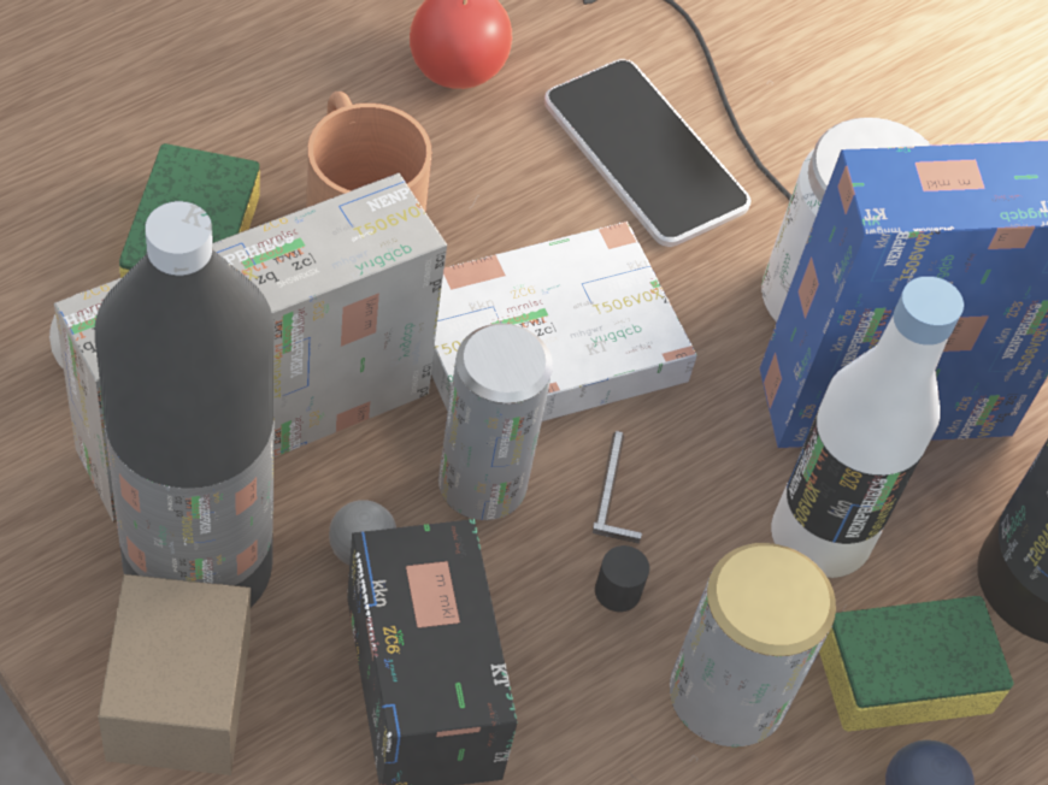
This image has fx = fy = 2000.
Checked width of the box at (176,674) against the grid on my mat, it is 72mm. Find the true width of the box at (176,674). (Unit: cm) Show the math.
Real size ~ 7.2 cm, as given
No estimate is needed, so the answer is 7.2 cm.
